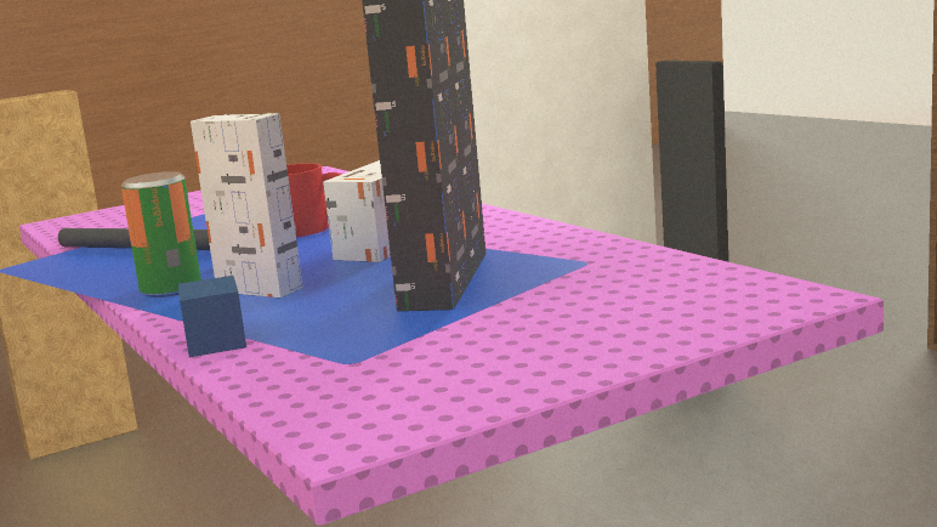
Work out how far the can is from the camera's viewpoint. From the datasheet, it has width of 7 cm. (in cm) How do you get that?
Actual size = 7.0 cm (from the question)
Endpoints: (130, 239), (192, 229)
Size in pixels = √((192 - 130)² + (239 - 229)²) = 63 px
Focal length ≈ 1080 px
Depth = focal length · actual size / size in pixels = 1080 · 7.0 / 63 = 120.0 cm
